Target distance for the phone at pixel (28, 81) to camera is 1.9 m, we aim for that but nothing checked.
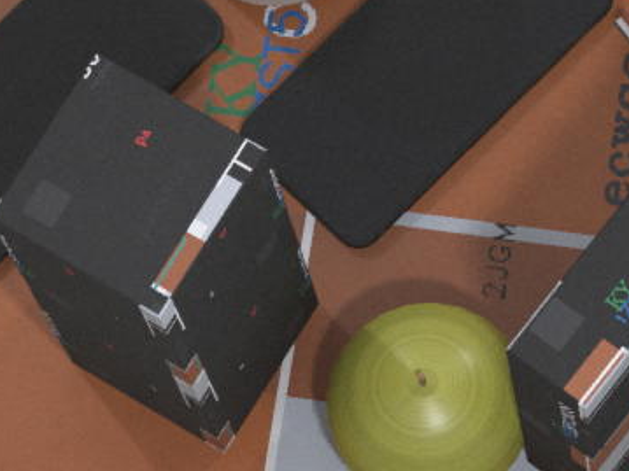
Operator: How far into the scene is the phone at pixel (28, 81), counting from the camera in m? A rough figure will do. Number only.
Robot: 1.8
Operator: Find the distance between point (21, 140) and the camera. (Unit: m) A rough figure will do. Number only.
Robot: 1.8
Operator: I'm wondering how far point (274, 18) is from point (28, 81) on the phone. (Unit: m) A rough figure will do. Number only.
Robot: 0.1
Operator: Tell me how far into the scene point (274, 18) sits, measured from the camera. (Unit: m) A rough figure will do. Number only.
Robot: 1.8
